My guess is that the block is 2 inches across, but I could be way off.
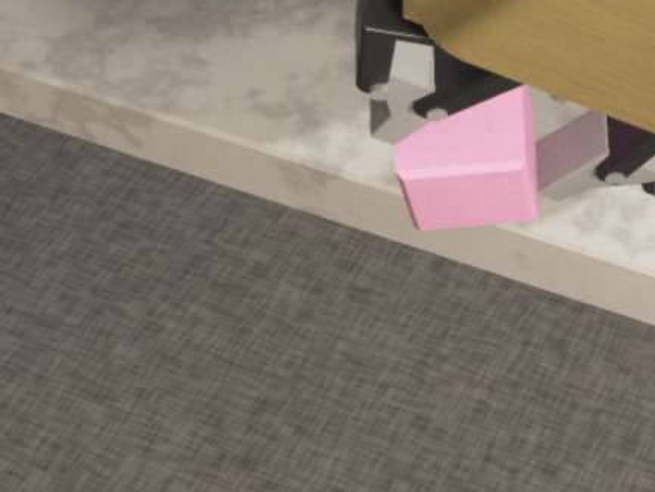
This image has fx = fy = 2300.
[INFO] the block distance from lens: 19.6 inches.
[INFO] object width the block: 1.2 inches.
